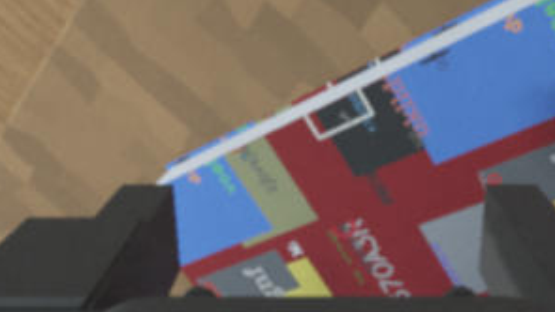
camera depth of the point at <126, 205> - 12.4 cm
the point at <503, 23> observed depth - 12.9 cm
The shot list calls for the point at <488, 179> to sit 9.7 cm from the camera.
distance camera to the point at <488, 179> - 14.6 cm
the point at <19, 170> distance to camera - 23.1 cm
